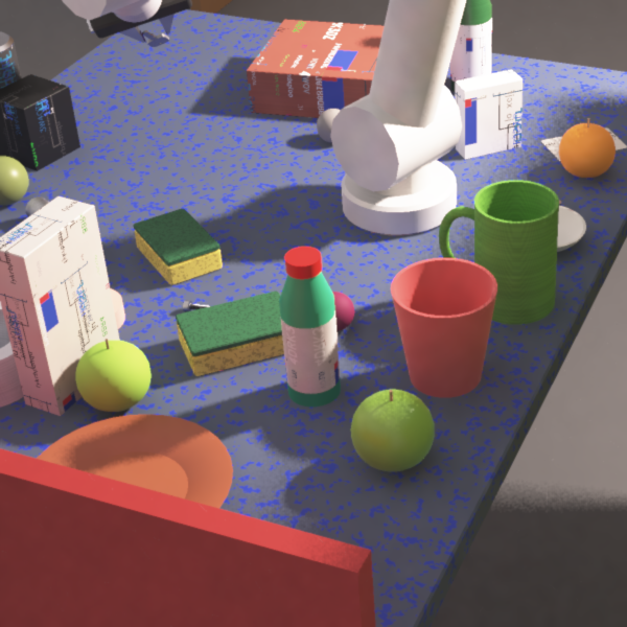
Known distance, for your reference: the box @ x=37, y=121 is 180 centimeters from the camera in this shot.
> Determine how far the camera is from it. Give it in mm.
1800 mm.
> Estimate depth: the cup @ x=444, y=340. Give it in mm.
1350 mm.
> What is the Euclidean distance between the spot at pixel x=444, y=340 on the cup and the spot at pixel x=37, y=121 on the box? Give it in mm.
755 mm.
